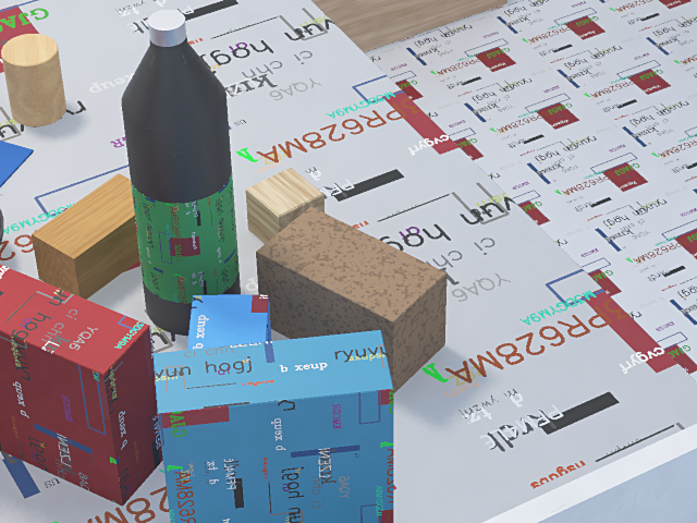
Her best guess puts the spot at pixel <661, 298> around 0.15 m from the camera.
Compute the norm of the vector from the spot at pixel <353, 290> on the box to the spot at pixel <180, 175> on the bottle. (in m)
Approx. 0.18 m
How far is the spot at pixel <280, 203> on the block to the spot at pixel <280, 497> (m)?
Approx. 0.42 m
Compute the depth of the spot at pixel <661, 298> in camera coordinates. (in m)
Approx. 2.62 m
